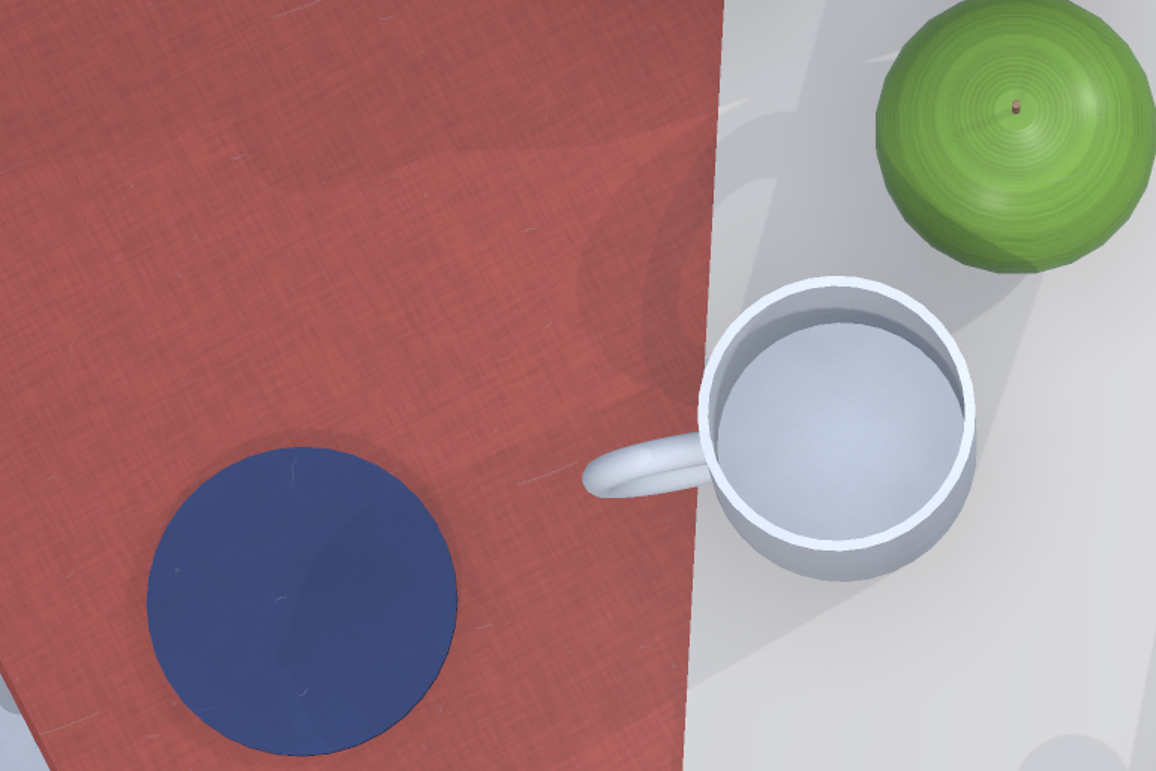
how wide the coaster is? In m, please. 0.09 meters
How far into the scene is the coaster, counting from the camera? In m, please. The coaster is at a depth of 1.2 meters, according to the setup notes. 1.2 meters
